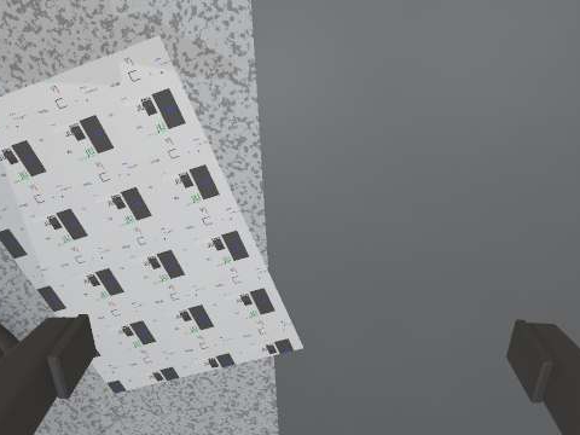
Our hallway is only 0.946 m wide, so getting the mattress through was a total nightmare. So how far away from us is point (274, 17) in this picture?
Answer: Depth: 0.31 m.
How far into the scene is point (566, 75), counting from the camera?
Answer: Around 0.31 m.
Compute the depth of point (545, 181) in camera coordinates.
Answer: 0.346 m, roughly.
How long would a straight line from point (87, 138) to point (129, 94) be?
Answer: Estimated: 0.051 m.
